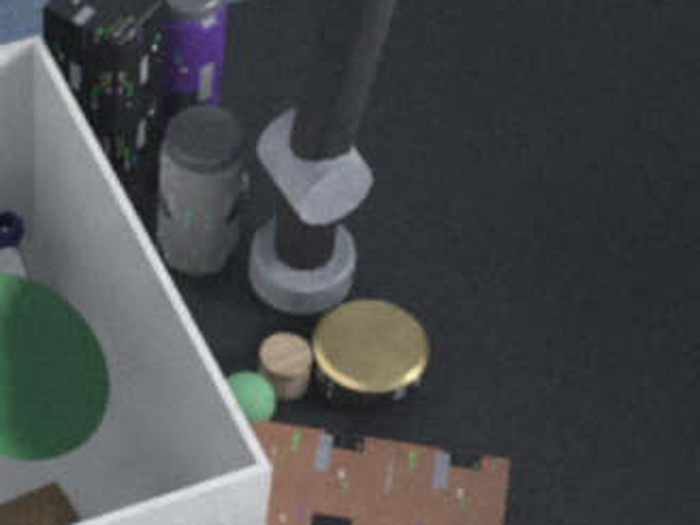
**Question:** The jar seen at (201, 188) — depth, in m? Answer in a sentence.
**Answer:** The scene depth at the jar seen at (201, 188) is 2.04m.

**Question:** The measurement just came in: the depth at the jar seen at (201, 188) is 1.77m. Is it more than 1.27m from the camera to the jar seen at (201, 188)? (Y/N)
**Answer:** Y

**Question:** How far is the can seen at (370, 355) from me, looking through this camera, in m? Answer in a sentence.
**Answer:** The distance from the camera to the can seen at (370, 355) is 1.77m.

